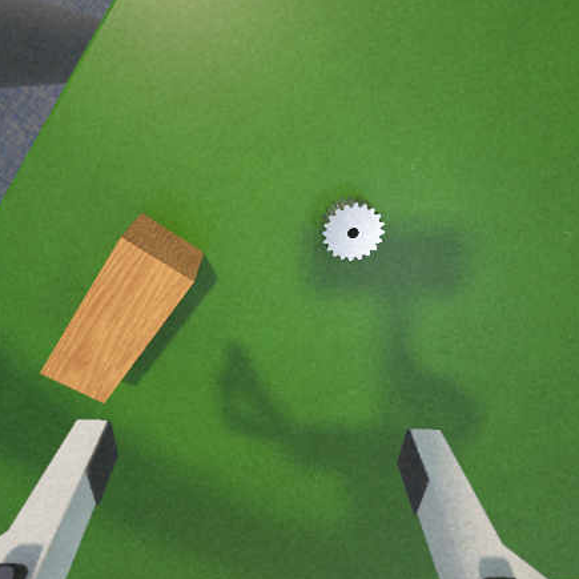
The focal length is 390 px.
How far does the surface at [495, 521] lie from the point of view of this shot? Somewhere near 0.384 m.
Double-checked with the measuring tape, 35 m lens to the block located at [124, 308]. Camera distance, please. 35 m can't be right. It looks like about 0.202 m.
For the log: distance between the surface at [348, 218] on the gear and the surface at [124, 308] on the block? Roughly 0.129 m in a straight line.
